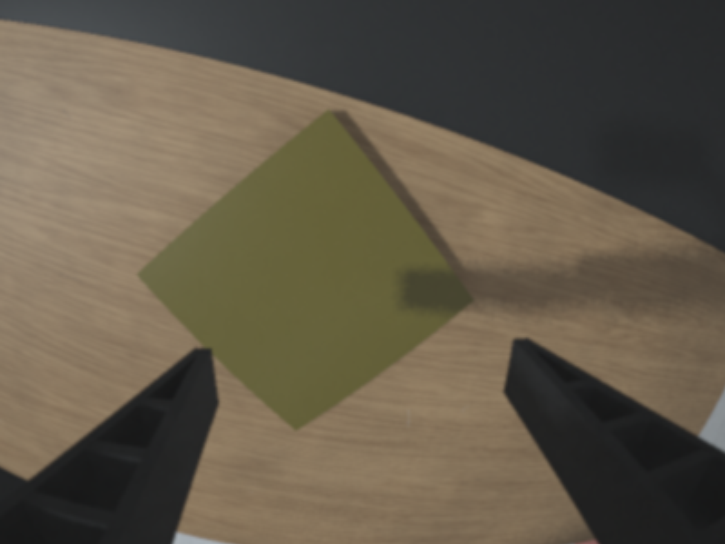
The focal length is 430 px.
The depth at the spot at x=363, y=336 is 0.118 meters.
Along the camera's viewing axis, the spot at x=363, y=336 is 0.118 meters out.
